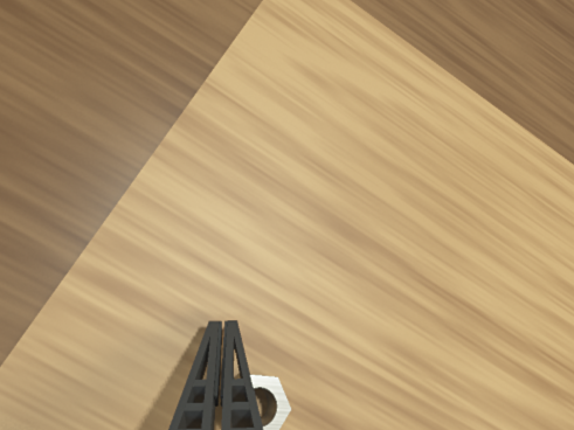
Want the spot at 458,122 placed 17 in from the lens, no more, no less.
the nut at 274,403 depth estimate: 6.1 in
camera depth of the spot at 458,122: 9.1 in
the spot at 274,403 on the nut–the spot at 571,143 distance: 8.3 in
